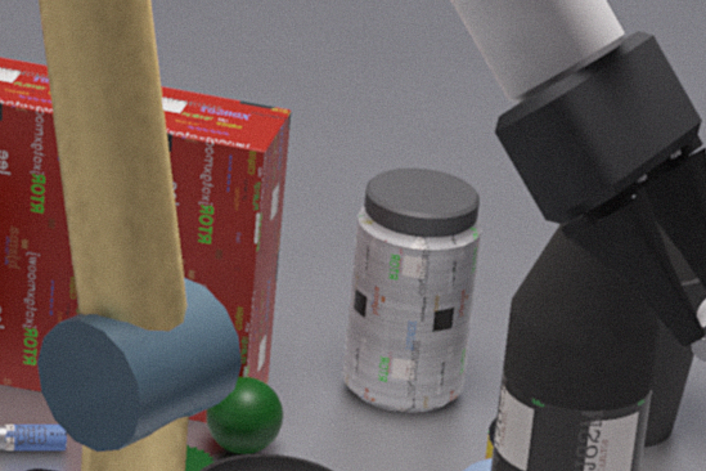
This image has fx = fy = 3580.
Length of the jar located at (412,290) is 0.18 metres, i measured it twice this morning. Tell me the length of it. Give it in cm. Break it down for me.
Physical size = 18.0 cm (from the question)
So the length is 18.0 cm.
